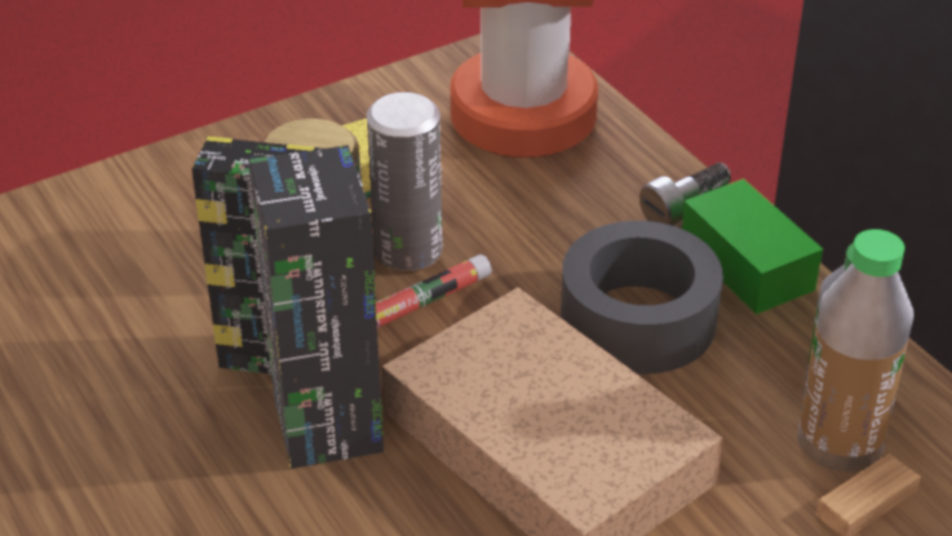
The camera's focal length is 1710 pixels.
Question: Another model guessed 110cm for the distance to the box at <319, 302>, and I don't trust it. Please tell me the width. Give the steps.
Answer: Depth ≈ 107.1 cm
Opposite edges: (264, 312), (375, 300)
Span in the image = √((375 - 264)² + (312 - 300)²) = 112 px
Real span = depth × span in the image / focal length = 107.1 × 112 / 1710 = 7.0 cm
